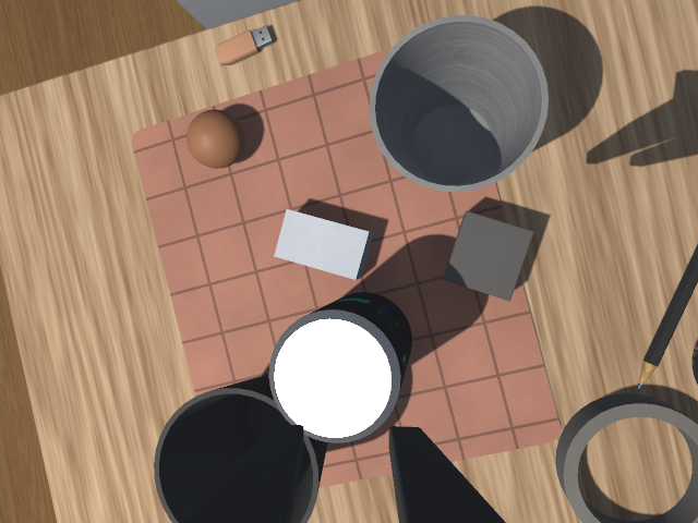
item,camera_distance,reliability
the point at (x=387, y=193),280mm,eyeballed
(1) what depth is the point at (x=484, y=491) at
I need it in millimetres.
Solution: 381mm
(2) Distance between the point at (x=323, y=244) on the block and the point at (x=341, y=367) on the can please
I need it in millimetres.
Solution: 117mm
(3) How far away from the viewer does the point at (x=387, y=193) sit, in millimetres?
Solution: 385mm
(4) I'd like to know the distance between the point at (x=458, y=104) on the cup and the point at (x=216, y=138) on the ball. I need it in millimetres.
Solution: 162mm
